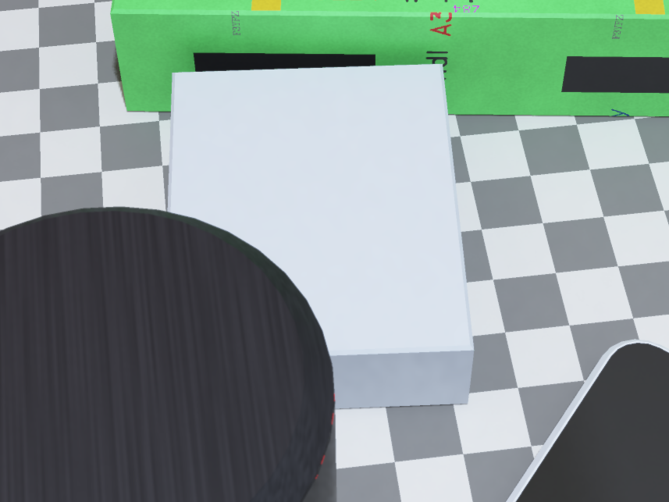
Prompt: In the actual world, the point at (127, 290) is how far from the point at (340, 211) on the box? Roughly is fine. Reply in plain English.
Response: Measured in 3D, the distance from the point at (340, 211) on the box to the point at (127, 290) is 0.14 m.

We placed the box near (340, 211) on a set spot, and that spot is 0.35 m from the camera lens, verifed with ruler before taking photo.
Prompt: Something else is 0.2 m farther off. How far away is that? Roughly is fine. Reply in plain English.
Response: That comes to 0.55 m.

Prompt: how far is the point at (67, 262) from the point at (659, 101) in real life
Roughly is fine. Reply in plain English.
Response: The point at (659, 101) and the point at (67, 262) are 0.21 m apart.

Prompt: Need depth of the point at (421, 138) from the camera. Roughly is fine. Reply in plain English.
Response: The z-distance from the camera to the point at (421, 138) is 0.36 m.

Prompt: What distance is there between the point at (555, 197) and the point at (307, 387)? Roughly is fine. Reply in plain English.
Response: From the point at (555, 197) to the point at (307, 387) it is 0.19 m.

